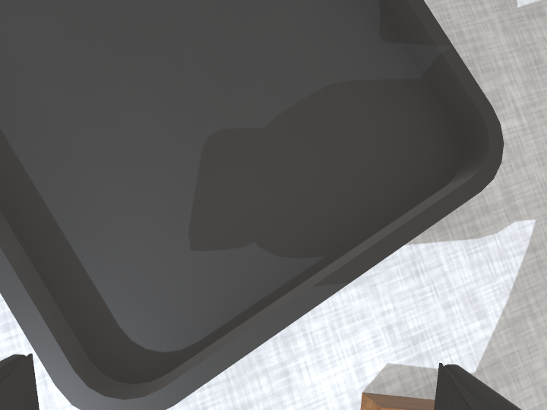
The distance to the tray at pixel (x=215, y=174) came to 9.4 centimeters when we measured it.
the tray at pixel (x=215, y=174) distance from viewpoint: 9.4 centimeters
